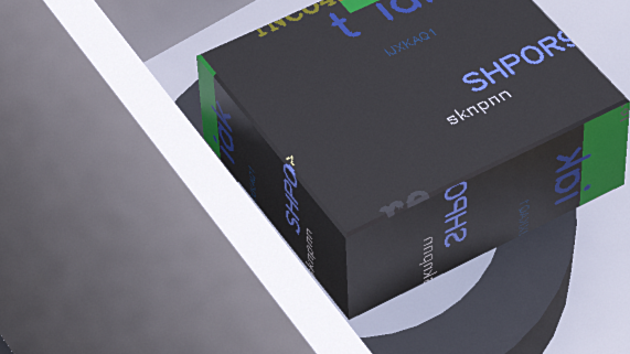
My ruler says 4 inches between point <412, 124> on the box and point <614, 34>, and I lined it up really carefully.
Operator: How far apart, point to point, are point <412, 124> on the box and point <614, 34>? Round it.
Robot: 4 inches
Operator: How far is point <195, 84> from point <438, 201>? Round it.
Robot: 3 inches
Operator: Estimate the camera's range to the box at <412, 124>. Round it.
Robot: 23 inches
